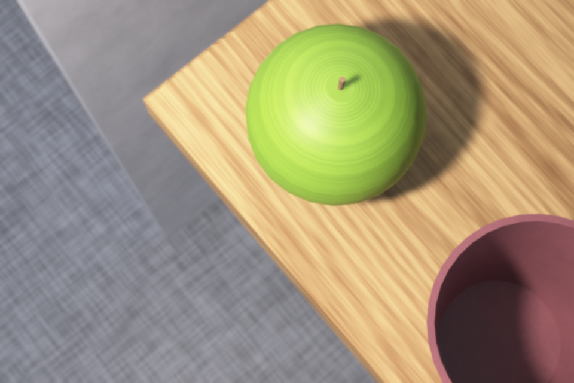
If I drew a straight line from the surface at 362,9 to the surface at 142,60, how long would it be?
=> 29.6 centimetres
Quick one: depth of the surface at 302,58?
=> 40.8 centimetres
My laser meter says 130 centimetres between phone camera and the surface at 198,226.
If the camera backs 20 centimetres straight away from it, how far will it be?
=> 150 centimetres
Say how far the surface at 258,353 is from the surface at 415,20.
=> 83.4 centimetres
